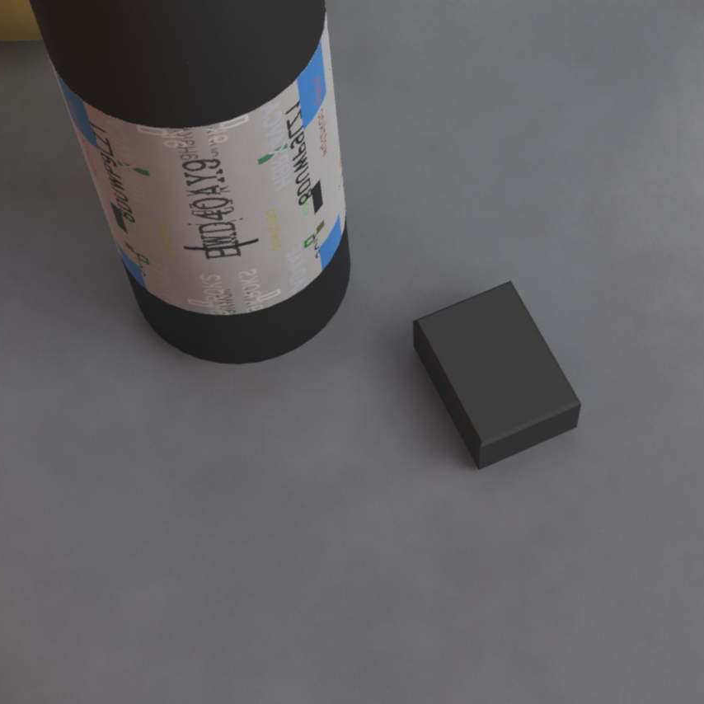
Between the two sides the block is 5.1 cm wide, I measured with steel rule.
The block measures 5.1 cm across.
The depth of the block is 64.6 cm.
